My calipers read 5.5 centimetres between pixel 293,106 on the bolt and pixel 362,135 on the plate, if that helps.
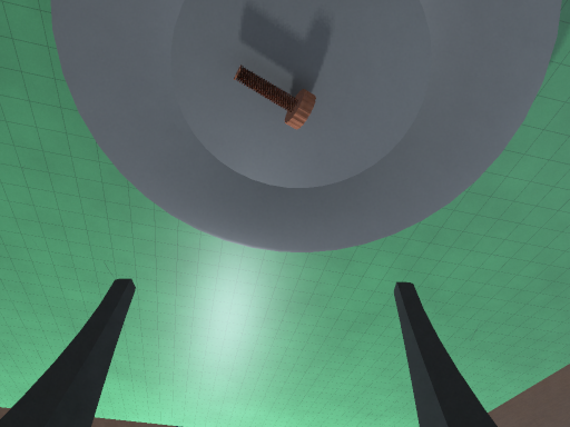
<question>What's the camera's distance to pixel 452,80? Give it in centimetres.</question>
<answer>20.7 cm</answer>
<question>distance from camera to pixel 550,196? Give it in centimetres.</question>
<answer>27.3 cm</answer>
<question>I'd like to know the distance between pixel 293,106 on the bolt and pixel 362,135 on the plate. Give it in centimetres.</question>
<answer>5.5 cm</answer>
